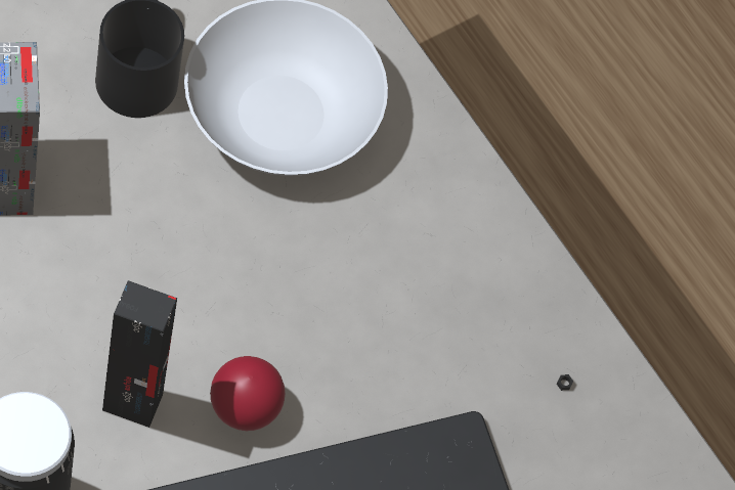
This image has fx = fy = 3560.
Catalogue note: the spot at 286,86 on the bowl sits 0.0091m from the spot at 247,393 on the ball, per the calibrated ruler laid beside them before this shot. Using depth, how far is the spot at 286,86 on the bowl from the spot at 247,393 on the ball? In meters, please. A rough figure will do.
0.0091m can't be right. It looks like about 0.4m.

